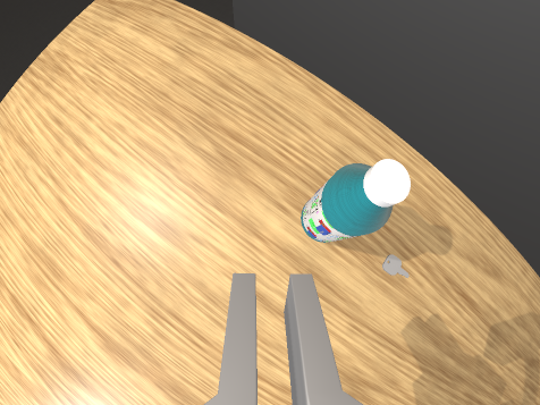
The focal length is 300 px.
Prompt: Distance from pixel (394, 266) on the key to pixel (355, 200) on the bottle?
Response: About 20.1cm, straight-line.

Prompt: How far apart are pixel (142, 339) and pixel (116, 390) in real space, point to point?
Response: 9.4cm or so.

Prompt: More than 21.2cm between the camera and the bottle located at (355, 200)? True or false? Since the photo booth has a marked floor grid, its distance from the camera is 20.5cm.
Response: false

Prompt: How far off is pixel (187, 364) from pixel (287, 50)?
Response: I get 91.3cm.

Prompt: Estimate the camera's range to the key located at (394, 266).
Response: The camera is 35.2cm from the key located at (394, 266).

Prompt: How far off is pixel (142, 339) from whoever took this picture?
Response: 32.2cm.

